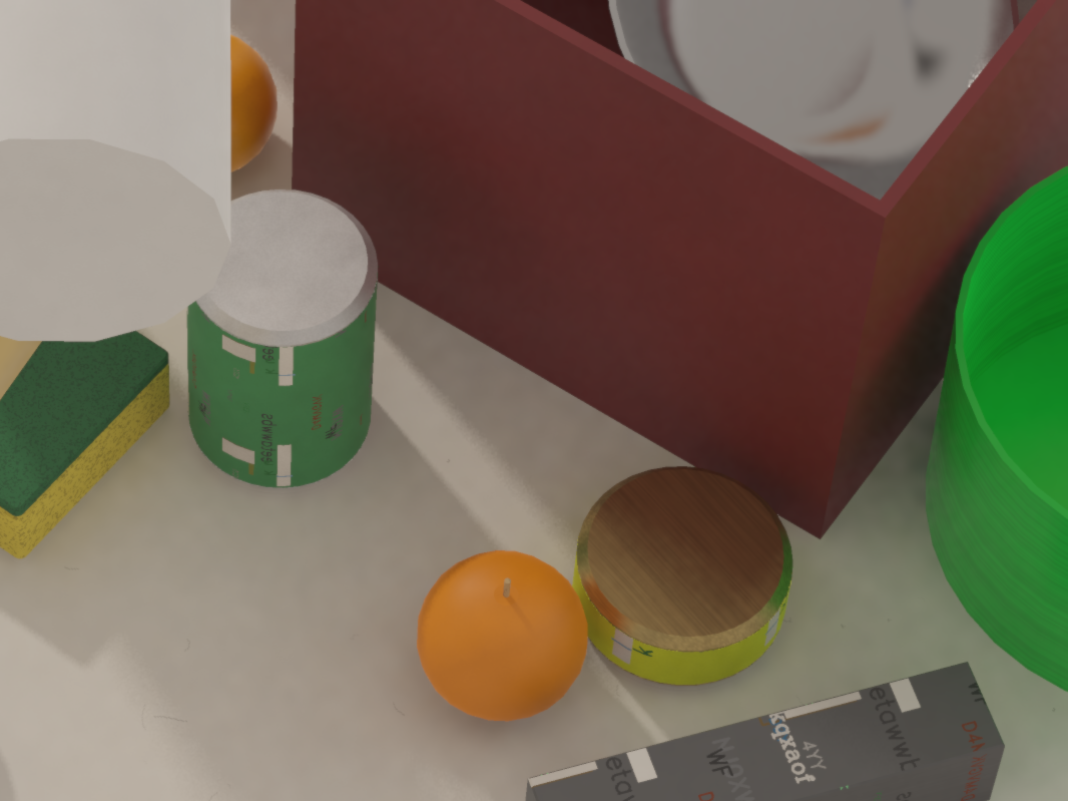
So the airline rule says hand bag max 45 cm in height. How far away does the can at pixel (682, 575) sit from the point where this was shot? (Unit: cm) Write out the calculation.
True span ≈ 8.3 cm
Edge pixels: (575, 562), (788, 589)
Span in pixels = √((788 - 575)² + (589 - 562)²) = 215 px
Focal length ≈ 4640 px
Depth = focal length × true span / span in pixels = 4640 × 8.3 / 215 = 179.1 cm
